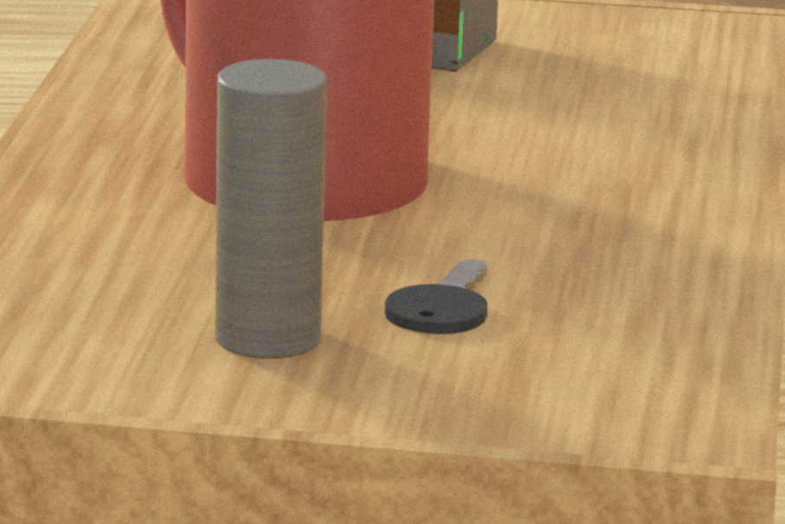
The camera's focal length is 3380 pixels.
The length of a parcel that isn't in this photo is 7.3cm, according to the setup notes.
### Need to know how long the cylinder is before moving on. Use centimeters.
roughly 7.5 cm

